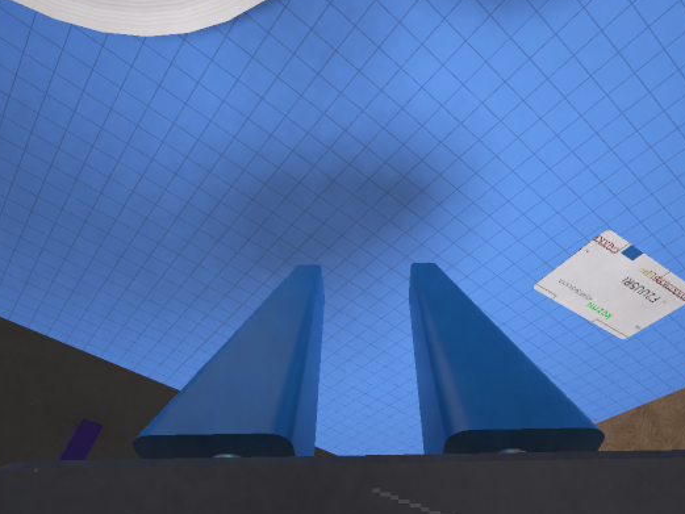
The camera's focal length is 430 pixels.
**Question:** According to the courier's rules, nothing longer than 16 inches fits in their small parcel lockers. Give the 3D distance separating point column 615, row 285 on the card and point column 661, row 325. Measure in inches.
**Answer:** 2.2 inches.

